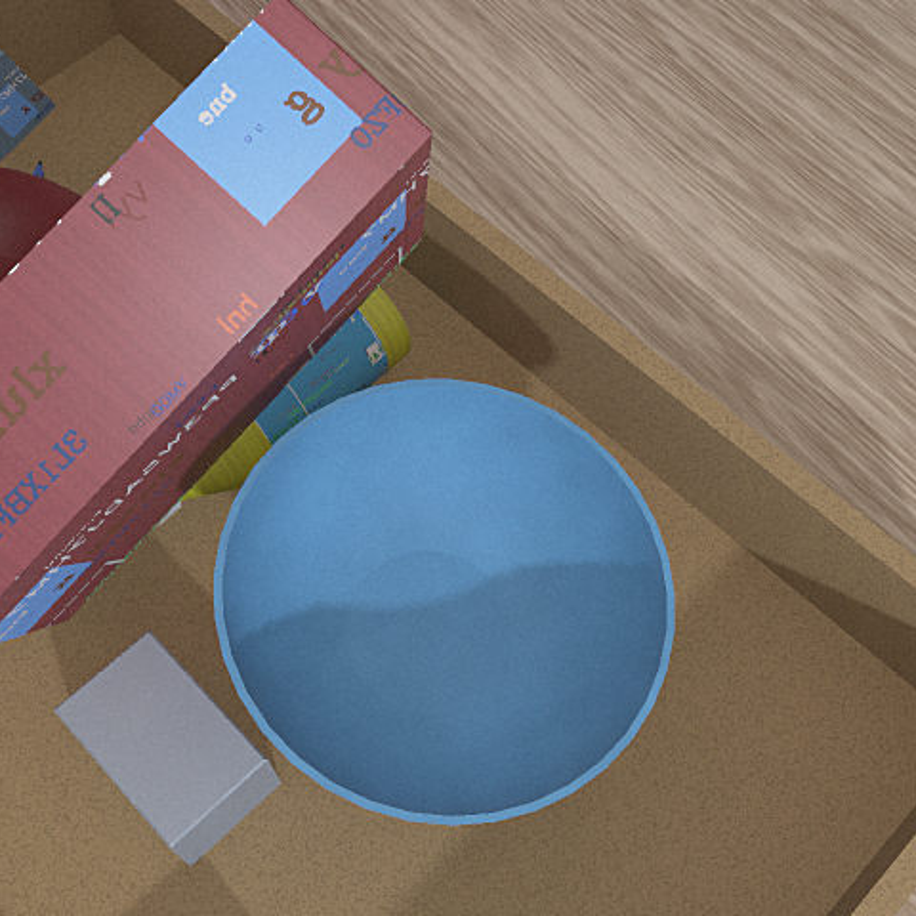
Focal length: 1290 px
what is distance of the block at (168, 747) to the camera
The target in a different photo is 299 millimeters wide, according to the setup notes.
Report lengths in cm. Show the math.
Physical size ≈ 4.7 cm
Opposite edges: (120, 789), (216, 704)
Size in the image = √((216 - 120)² + (789 - 704)²) = 128 px
Depth = focal length × physical size / size in the image = 1290 × 4.7 / 128 = 47.4 cm
